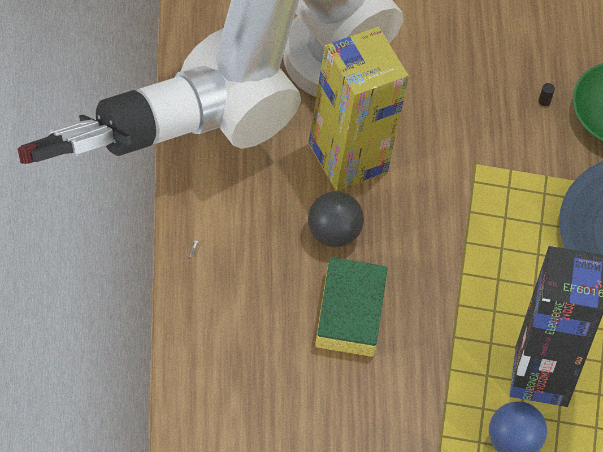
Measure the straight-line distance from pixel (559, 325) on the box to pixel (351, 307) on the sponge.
0.9 ft
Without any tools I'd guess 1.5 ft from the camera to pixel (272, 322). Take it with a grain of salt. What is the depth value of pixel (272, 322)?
10 ft
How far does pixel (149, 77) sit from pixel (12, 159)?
0.9 ft
